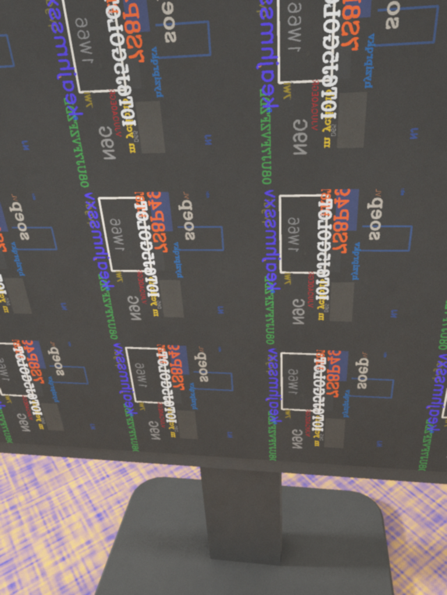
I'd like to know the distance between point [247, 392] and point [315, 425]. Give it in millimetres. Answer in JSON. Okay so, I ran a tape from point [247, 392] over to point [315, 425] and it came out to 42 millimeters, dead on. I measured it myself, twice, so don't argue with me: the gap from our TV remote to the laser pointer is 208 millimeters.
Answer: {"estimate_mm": 42}
